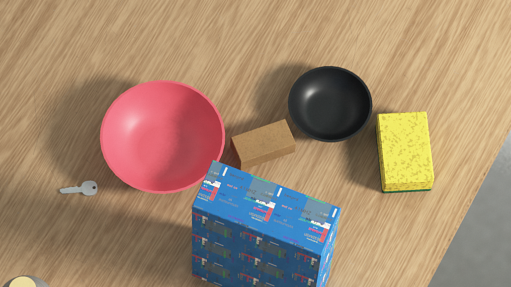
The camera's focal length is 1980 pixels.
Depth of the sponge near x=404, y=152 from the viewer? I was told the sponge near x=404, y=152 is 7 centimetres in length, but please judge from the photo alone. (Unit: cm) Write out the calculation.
Physical size ≈ 9.5 cm
Endpoints: (400, 113), (408, 191)
Size in the image = √((408 - 400)² + (191 - 113)²) = 78 px
Distance = focal length × physical size / size in the image = 1980 × 9.5 / 78 = 241.2 cm
